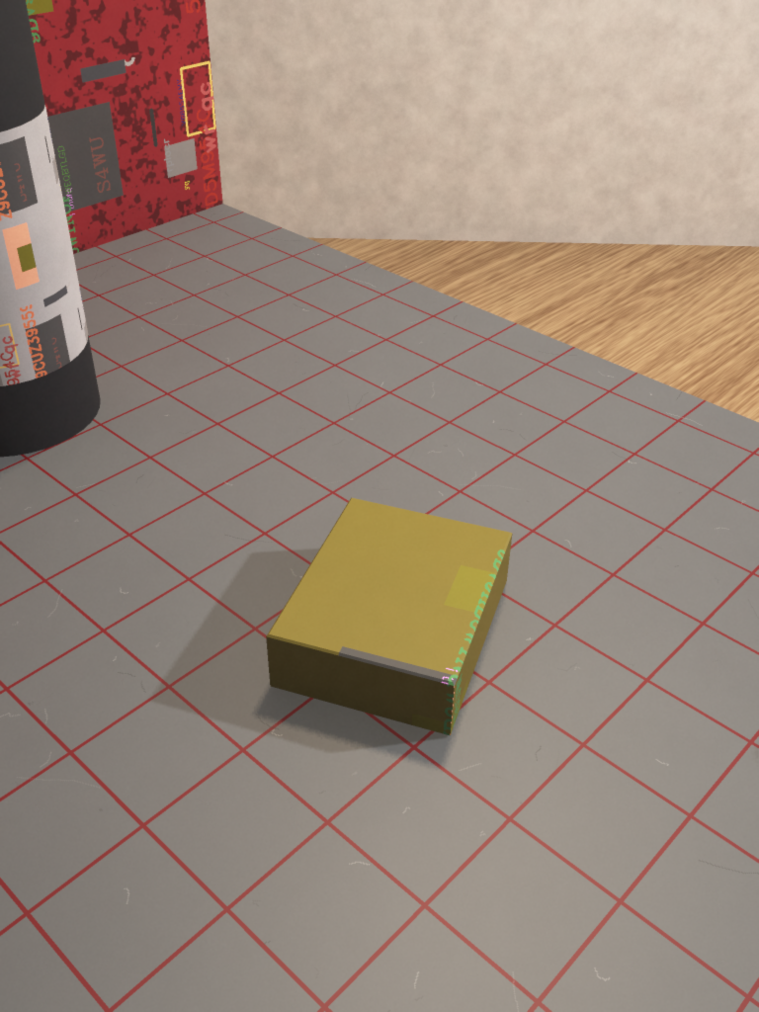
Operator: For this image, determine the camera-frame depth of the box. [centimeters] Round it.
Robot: 37 cm
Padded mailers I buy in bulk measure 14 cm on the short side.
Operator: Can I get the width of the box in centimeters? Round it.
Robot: 8 cm
